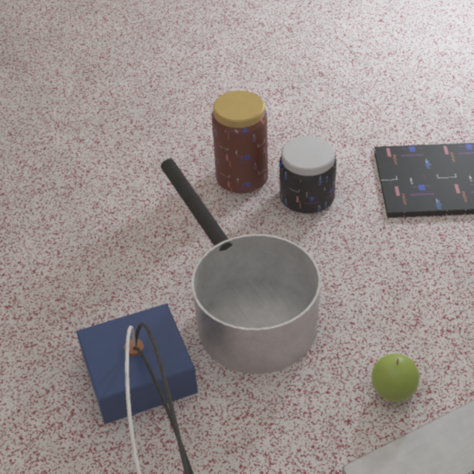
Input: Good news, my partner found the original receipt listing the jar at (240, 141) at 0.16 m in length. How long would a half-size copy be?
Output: 0.08 m
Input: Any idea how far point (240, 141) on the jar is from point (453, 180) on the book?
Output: Approximately 0.35 m
